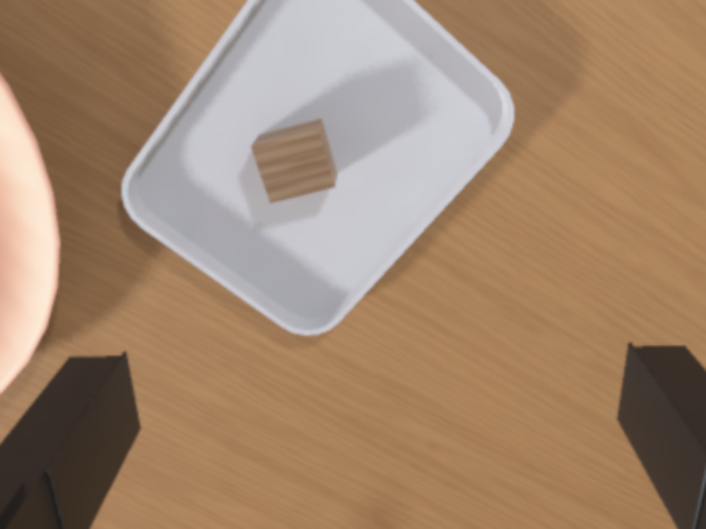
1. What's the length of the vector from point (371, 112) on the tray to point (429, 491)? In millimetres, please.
About 178 mm.
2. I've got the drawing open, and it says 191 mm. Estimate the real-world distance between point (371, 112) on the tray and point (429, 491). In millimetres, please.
191 mm.
